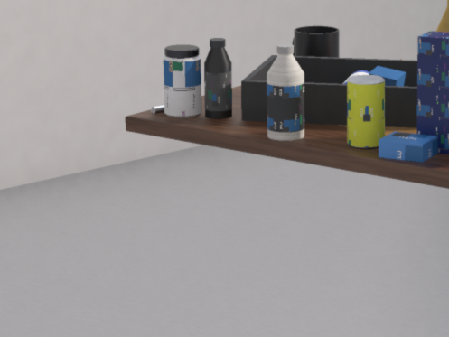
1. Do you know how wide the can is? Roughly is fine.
Roughly 6 cm
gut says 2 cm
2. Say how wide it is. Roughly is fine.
Roughly 6 cm
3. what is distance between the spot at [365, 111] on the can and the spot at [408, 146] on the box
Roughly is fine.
Roughly 12 cm
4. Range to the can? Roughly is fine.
Roughly 322 cm
